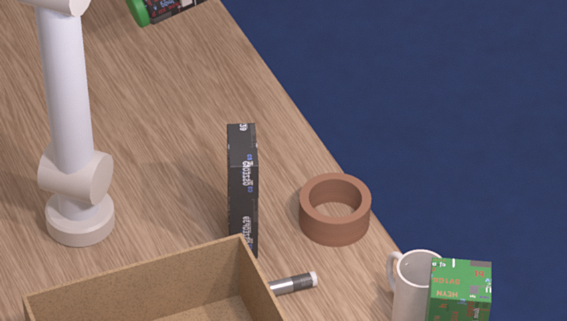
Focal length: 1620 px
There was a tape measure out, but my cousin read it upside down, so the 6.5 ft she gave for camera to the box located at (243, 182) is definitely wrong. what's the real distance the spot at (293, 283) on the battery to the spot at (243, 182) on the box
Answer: 0.5 ft
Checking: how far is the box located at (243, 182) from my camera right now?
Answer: 7.1 ft
